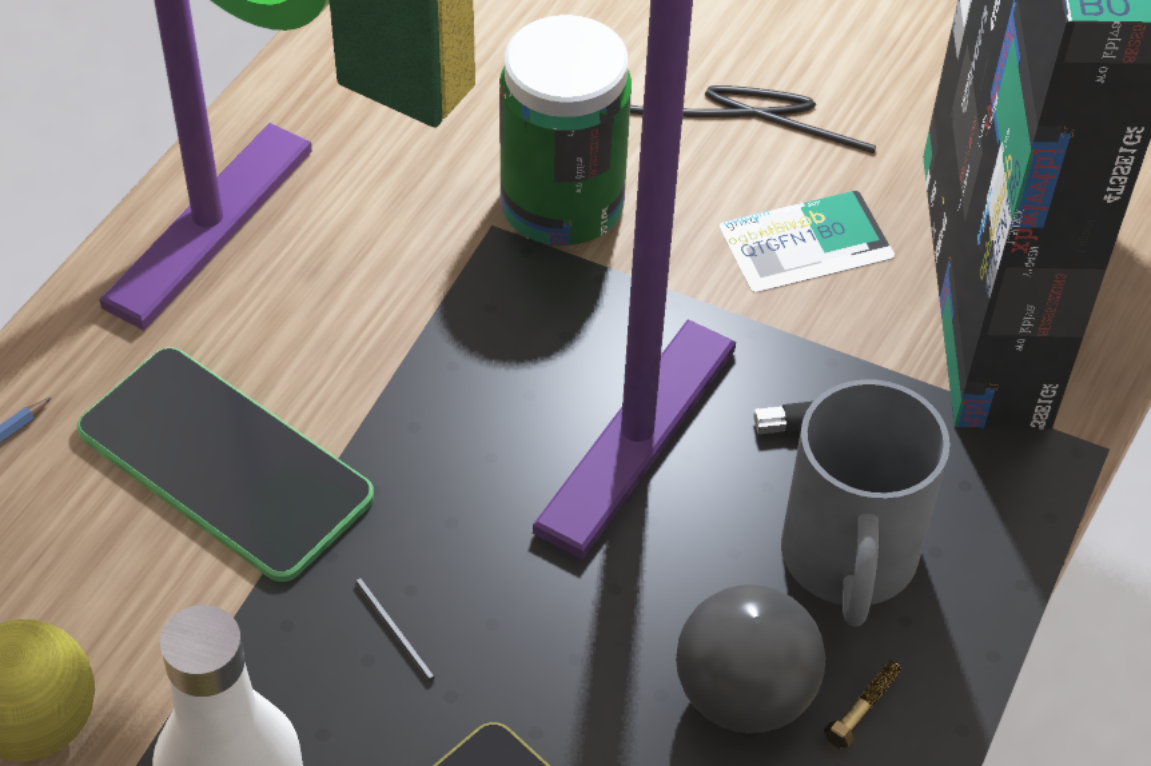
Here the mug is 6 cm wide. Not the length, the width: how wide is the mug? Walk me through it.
Physical span = 6.0 cm (your figure)
Answer: 6.0 cm
